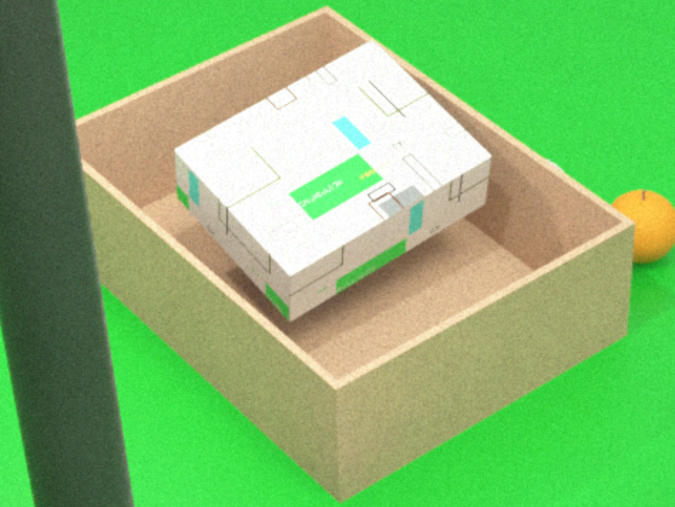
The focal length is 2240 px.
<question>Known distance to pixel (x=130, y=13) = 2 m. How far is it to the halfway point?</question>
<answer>1 m</answer>
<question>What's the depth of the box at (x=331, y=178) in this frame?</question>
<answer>1.61 m</answer>
